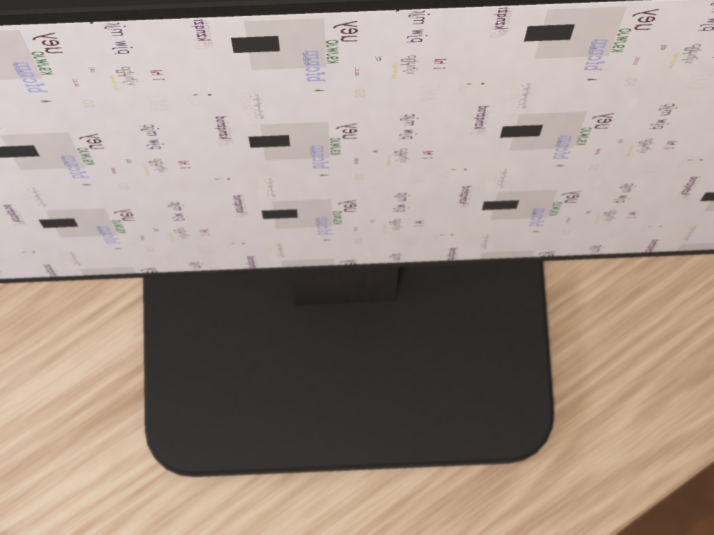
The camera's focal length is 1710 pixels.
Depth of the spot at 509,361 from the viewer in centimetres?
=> 92.6 cm.
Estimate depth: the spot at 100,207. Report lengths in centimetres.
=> 71.2 cm.
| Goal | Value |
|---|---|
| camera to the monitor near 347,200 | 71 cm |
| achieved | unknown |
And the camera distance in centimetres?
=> 71.8 cm.
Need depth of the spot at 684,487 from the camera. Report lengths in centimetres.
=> 177.6 cm.
